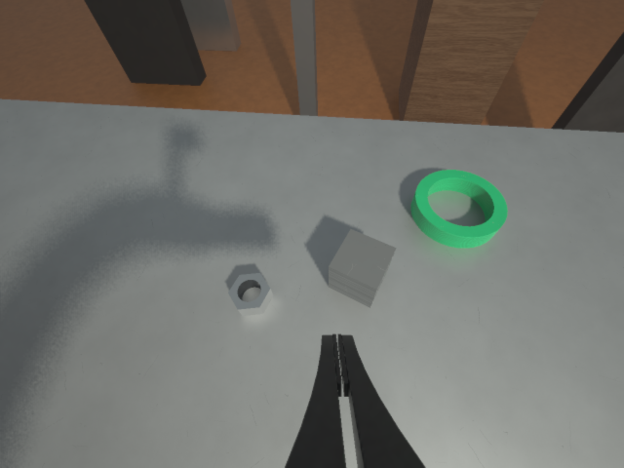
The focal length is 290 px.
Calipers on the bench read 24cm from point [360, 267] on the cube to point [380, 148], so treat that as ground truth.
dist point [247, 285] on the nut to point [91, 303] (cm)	17.8
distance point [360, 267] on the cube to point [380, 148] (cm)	24
